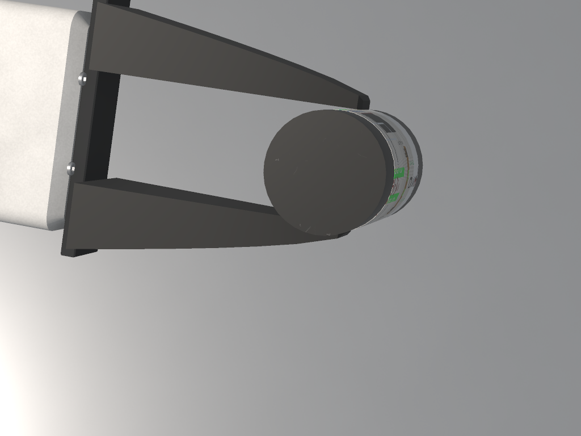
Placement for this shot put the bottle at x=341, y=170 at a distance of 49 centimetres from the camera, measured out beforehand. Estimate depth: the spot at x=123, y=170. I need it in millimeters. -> 725 millimetres
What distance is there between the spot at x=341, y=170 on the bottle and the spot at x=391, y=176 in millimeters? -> 18 millimetres
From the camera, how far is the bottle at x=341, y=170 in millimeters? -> 490 millimetres
